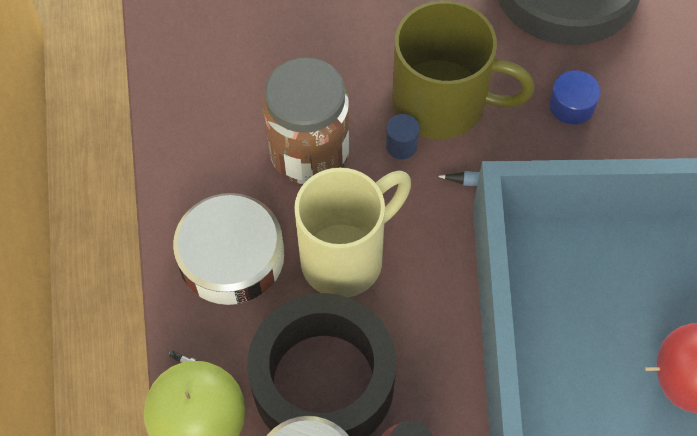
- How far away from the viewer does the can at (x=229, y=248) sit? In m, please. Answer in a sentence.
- The can at (x=229, y=248) sits 0.845 m from the camera.
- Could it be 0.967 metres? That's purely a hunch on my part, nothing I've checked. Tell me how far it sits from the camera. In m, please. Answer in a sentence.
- The distance between the lens and the can at (x=229, y=248) is 0.845 m.
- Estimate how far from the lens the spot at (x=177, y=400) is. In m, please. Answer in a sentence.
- Seen from the camera, the spot at (x=177, y=400) lies at a depth of 0.758 m.
